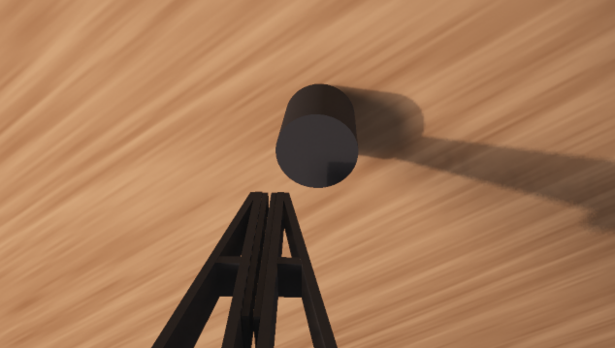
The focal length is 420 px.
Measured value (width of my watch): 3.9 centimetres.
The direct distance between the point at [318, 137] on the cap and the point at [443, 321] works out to 13.1 centimetres.
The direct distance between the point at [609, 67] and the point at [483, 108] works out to 4.2 centimetres.
